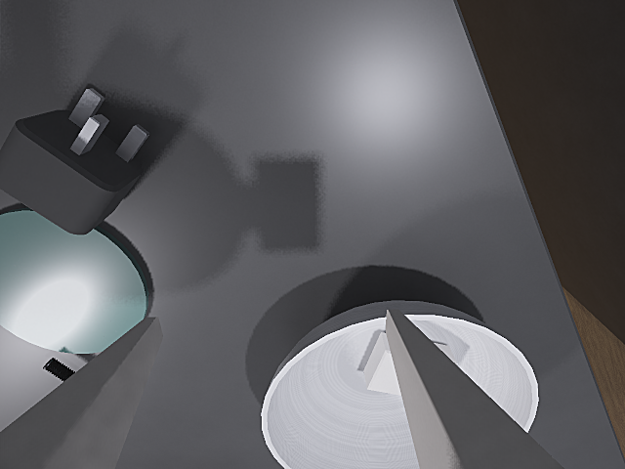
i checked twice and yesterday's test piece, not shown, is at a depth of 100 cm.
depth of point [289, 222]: 19 cm.
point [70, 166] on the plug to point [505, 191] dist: 20 cm.
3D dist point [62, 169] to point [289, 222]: 10 cm.
